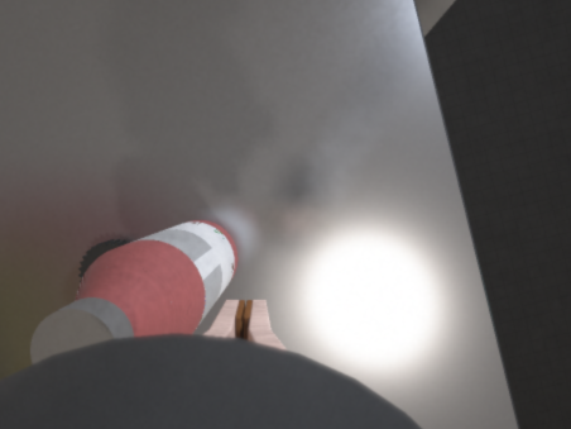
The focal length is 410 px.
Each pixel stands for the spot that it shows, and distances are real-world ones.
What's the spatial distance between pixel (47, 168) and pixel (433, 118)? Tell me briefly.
As the crow flies, pixel (47, 168) to pixel (433, 118) is 28.1 cm.
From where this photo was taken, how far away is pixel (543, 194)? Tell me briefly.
Pixel (543, 194) sits 104.3 cm from the camera.
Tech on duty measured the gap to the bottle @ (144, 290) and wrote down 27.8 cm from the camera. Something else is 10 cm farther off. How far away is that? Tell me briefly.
That would be 37.8 cm.
